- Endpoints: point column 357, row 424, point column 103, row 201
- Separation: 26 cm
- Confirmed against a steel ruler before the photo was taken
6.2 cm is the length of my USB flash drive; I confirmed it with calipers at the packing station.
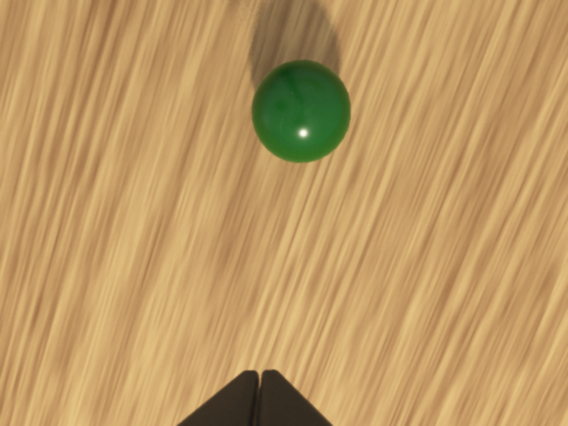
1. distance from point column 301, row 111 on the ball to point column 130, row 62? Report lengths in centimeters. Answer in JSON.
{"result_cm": 13.4}
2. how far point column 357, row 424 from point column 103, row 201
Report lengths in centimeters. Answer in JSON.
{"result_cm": 26}
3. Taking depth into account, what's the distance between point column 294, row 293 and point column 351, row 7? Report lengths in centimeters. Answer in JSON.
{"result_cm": 20.6}
